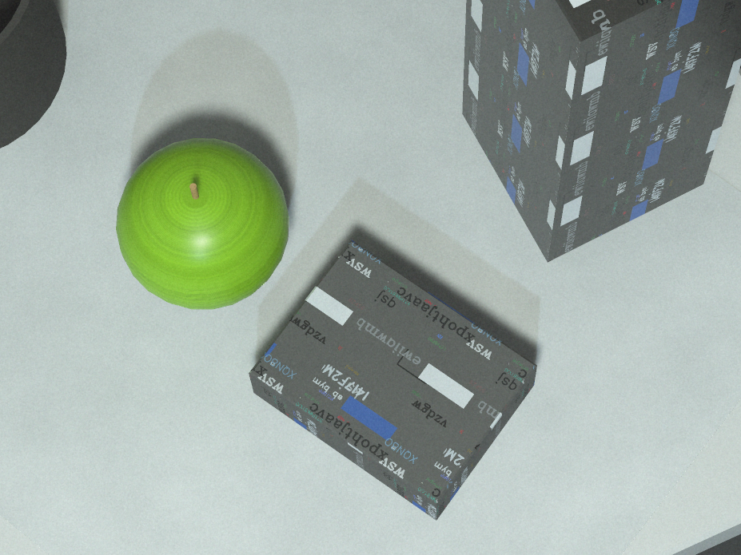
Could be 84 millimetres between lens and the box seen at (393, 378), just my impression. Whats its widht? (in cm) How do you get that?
Depth: about 86.2 cm
Endpoints: (297, 310), (490, 445)
Span in pixels = sqrt((490 - 297)^2 + (445 - 310)^2) = 236 px
Focal length: about 2330 px
True span = depth * span in pixels / focal length = 86.2 * 236 / 2330 = 8.7 cm
